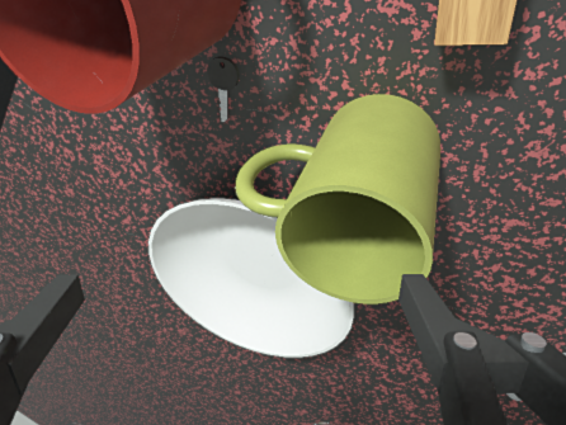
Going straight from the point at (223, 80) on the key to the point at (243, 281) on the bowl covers 19.7 cm.
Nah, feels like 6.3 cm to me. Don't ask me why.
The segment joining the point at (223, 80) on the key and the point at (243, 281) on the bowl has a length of 19.7 cm.
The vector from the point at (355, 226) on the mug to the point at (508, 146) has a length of 9.7 cm.
